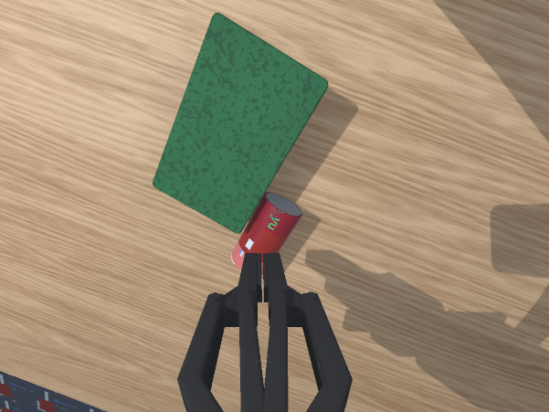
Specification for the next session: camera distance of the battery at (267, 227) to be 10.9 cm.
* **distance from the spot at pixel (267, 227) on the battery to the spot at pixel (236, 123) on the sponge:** 7.3 cm
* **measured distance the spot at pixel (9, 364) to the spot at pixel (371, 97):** 57.7 cm
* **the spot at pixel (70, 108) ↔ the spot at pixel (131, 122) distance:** 5.2 cm
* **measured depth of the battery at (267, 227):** 16.9 cm
